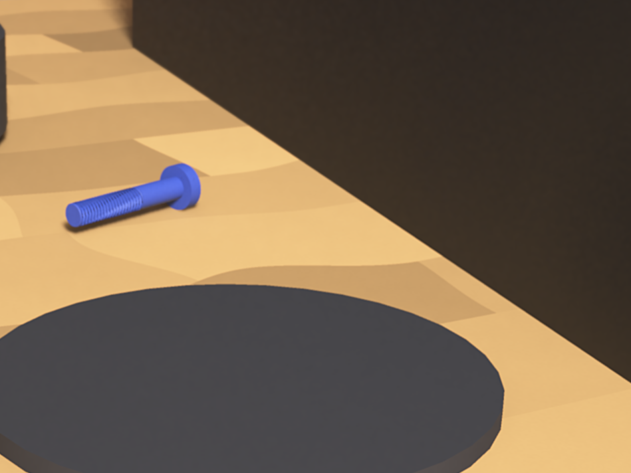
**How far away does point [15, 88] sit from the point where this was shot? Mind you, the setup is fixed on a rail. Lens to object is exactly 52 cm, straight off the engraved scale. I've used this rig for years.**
52 cm.

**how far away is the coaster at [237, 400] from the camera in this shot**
28 cm.

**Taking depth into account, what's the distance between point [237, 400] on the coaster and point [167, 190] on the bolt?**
12 cm.

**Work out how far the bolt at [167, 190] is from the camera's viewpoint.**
39 cm.

